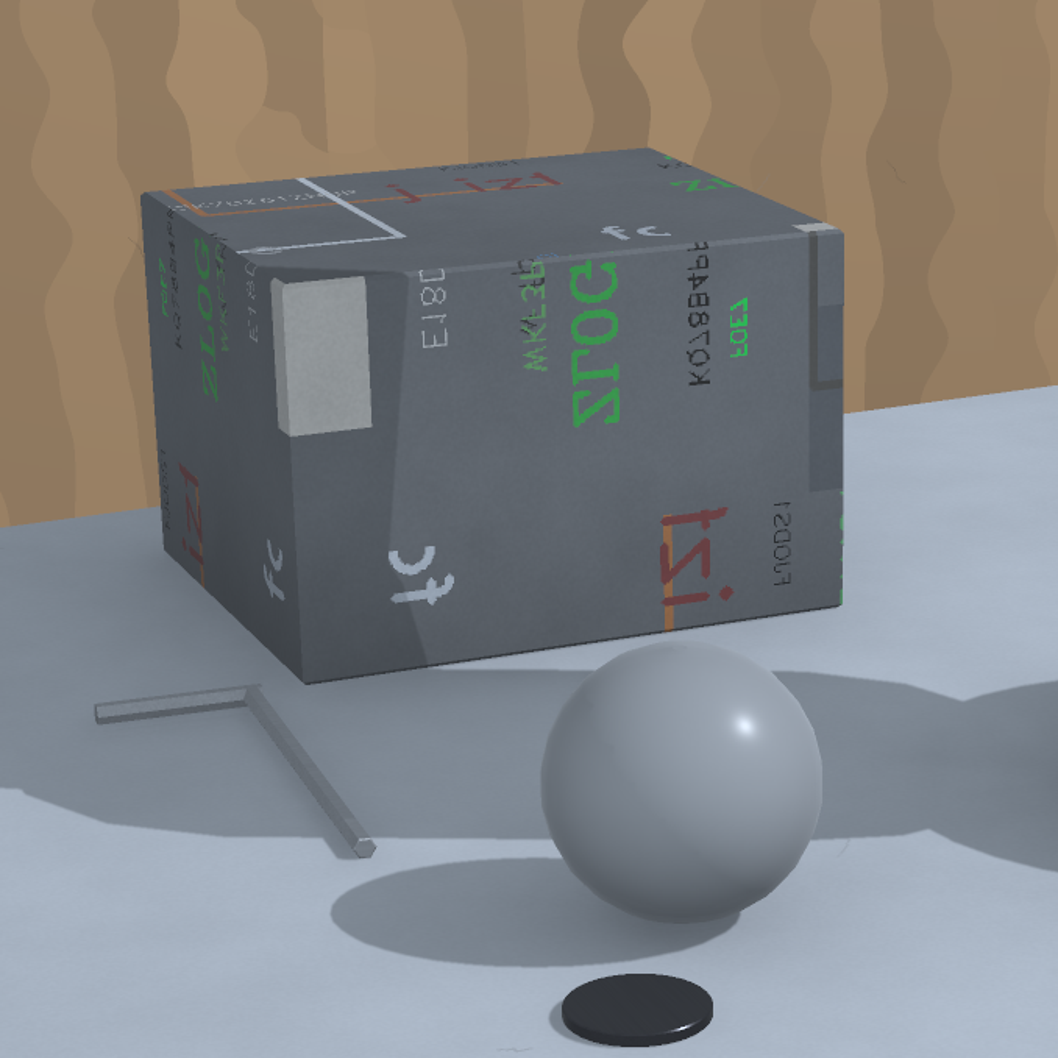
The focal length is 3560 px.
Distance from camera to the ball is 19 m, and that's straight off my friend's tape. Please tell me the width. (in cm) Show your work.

19 m can't be right, so I'll go by the picture.
Depth ≈ 52.9 cm
Opposite edges: (540, 781), (821, 781)
Apparent span = 821 − 540 = 281 px
True span = depth × apparent span / focal length = 52.9 × 281 / 3560 = 4.2 cm
